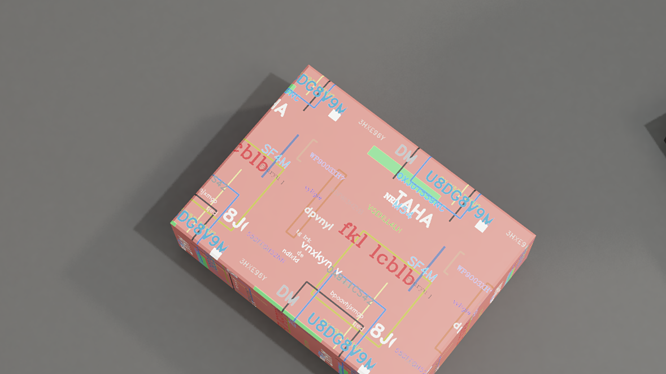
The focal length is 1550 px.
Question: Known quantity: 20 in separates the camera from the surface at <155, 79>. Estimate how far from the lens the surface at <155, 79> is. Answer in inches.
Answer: According to the information above, 20 in.

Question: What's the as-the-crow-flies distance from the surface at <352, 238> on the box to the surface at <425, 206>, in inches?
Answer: Straight line: 0.9 in.

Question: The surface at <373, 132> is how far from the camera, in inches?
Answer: It's 18.6 in away.

